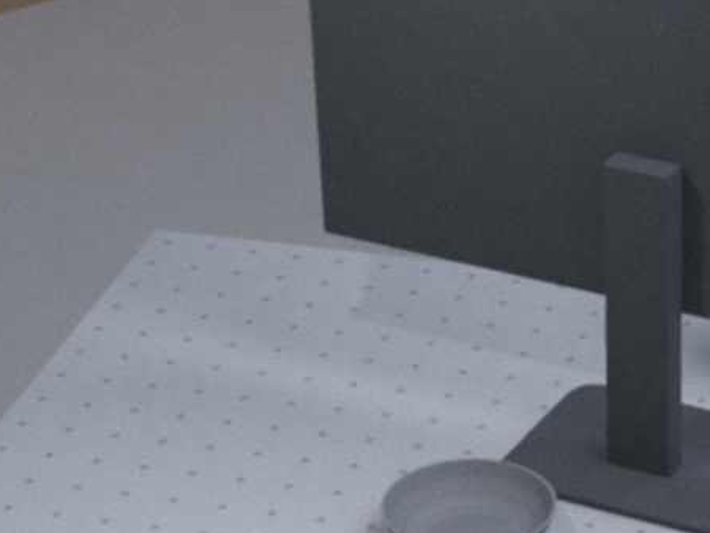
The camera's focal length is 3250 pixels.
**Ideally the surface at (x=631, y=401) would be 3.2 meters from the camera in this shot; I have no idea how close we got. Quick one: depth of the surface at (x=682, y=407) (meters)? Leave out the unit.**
2.7

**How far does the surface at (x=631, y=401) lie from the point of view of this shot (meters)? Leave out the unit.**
2.6

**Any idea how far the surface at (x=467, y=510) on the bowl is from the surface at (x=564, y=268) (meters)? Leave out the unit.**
0.2

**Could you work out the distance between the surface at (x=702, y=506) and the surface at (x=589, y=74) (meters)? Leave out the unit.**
0.4

